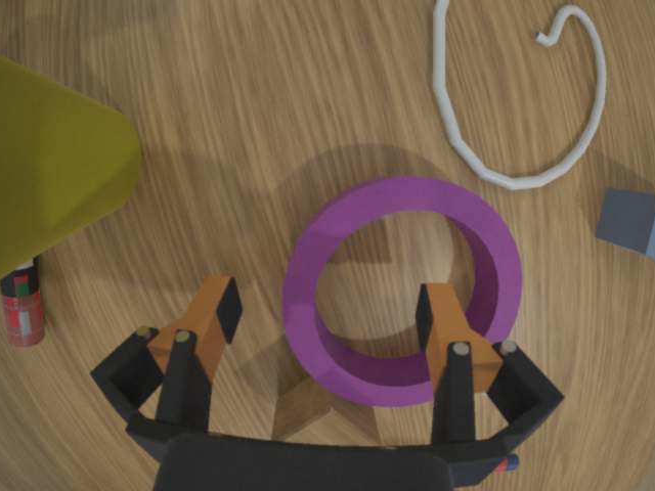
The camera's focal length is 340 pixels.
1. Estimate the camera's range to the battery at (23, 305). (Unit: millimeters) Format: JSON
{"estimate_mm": 128}
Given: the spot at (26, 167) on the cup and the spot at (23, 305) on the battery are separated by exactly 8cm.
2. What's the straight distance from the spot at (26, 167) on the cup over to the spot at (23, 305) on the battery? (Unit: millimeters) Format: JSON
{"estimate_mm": 80}
